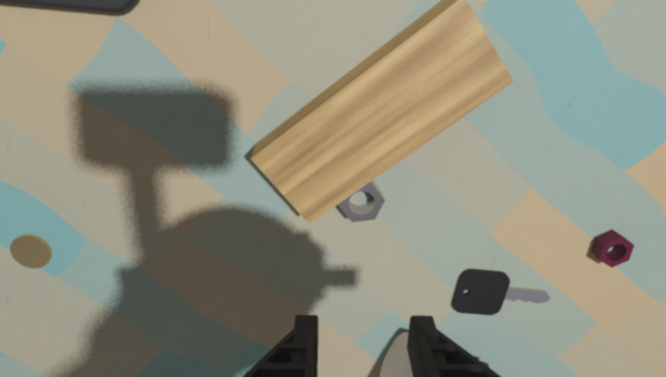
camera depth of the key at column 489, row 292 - 24.9 cm.
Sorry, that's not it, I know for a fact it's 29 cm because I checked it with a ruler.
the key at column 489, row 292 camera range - 29 cm.
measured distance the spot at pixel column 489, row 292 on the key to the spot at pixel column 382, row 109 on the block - 14.8 cm.
